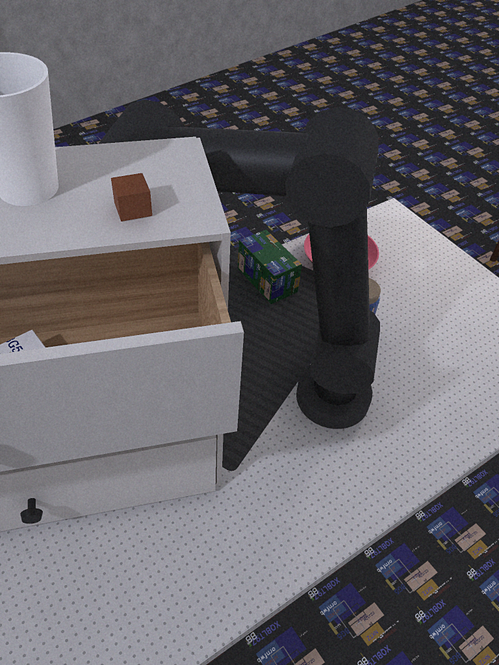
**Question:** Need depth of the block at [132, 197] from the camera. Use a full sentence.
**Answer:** The z-distance from the camera to the block at [132, 197] is 20.7in.

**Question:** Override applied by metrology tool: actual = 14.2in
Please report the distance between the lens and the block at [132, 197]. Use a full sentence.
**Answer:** In camera coordinates, the block at [132, 197] has a depth of 14.2in.

